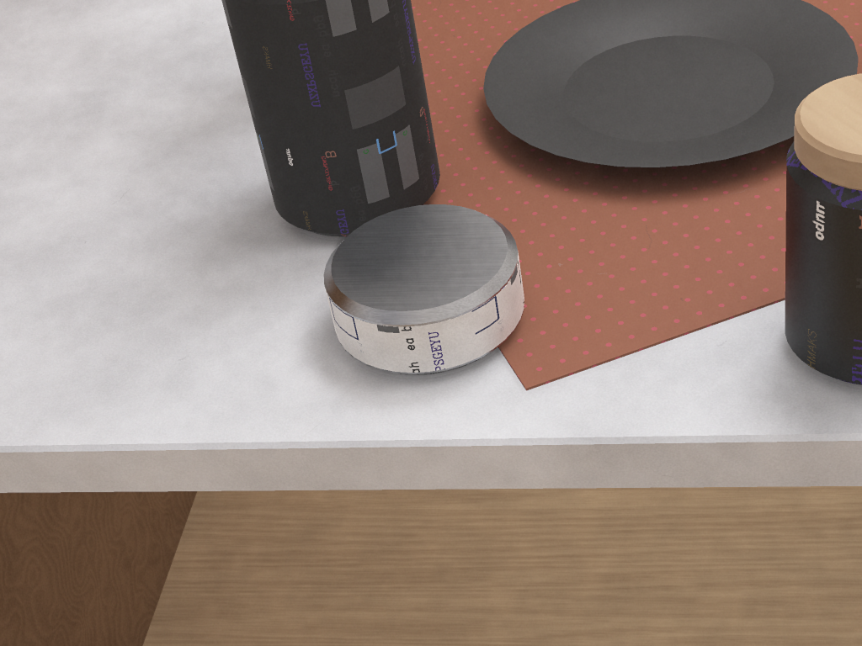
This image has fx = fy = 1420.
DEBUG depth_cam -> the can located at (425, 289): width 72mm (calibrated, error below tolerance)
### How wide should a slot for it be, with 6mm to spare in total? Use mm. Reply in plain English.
Going by the figure you gave, it's 78mm.

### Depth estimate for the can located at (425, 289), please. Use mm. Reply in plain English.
That's 521mm.

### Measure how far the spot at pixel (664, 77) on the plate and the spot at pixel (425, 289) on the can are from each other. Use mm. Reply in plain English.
211mm

